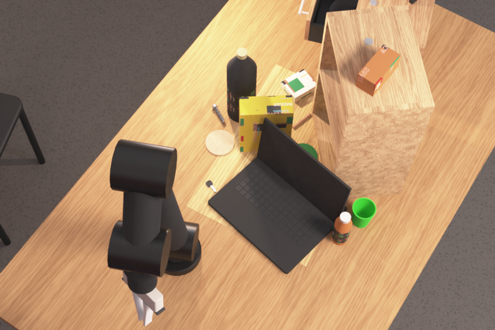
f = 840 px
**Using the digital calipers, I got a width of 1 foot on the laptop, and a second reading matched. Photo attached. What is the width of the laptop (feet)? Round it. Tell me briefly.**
1 foot wide.

